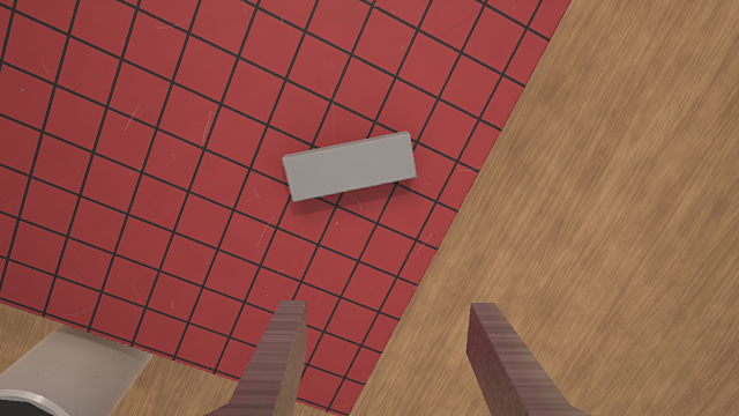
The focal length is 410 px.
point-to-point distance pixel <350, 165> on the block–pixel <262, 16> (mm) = 109
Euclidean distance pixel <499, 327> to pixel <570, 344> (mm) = 1199
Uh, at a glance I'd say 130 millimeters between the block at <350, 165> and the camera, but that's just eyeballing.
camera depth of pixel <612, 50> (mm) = 909
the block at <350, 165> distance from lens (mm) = 268
